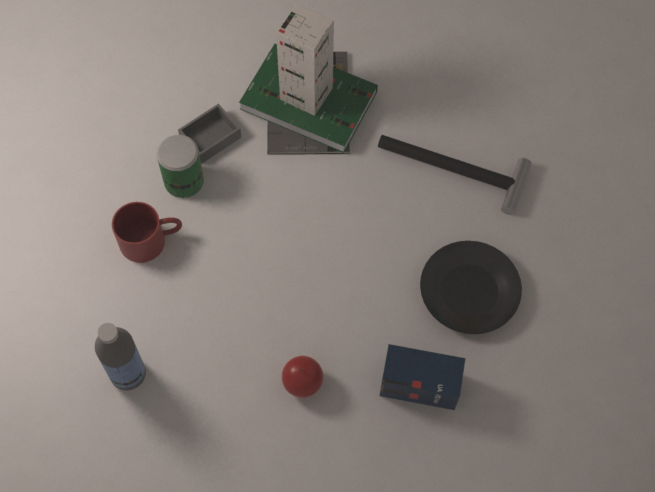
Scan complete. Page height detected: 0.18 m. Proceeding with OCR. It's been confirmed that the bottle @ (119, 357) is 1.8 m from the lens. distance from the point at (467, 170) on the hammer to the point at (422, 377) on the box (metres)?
0.46 m
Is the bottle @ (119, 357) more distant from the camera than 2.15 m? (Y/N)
N
